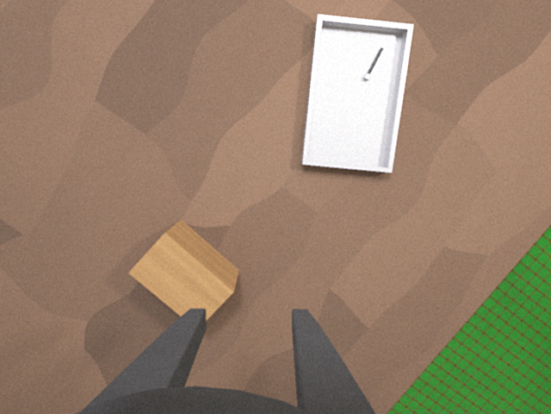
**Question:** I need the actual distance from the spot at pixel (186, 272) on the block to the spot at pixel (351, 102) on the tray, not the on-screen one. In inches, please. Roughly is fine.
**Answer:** Roughly 6 in.

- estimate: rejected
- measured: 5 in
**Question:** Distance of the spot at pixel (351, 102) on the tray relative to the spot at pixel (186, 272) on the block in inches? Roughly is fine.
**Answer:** 5 in.

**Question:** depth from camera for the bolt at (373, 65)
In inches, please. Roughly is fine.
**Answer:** Roughly 7 in.

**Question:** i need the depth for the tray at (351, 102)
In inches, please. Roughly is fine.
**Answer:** Roughly 8 in.

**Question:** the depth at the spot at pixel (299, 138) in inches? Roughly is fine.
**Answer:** Roughly 8 in.

